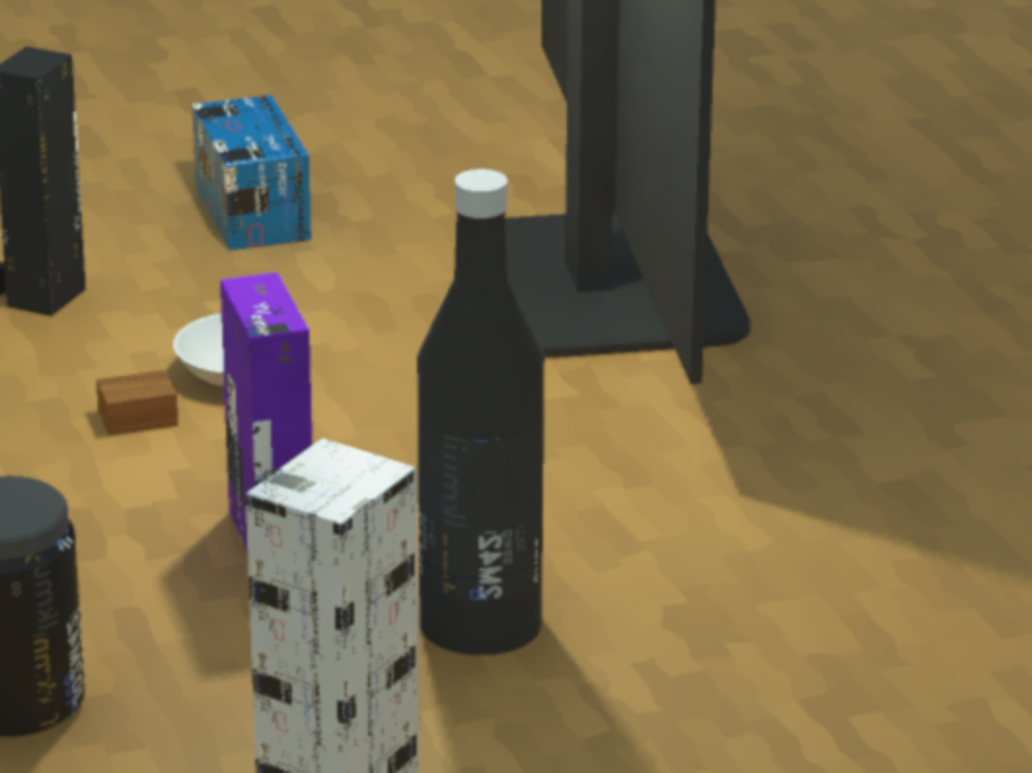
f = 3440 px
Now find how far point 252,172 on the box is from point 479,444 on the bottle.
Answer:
About 0.61 m apart.
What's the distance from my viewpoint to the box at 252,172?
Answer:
Maybe 2.59 m.
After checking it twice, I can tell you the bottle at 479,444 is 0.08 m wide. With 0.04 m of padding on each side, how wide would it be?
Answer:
Going by the figure you gave, it's 0.16 m.
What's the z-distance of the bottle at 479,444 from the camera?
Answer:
2.17 m from the camera.
